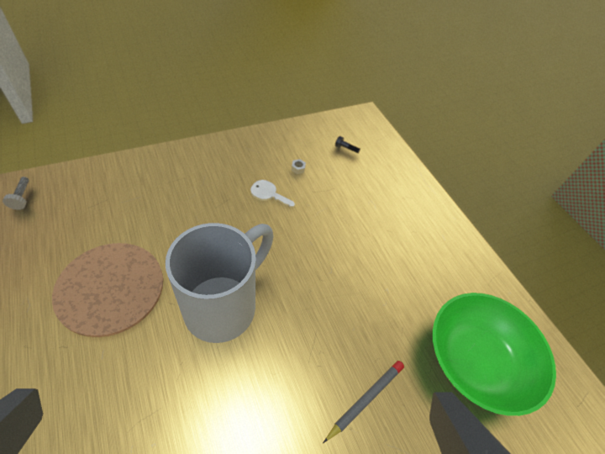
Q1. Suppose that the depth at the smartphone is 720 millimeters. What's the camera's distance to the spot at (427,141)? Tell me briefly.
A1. 1706 millimeters from the camera.

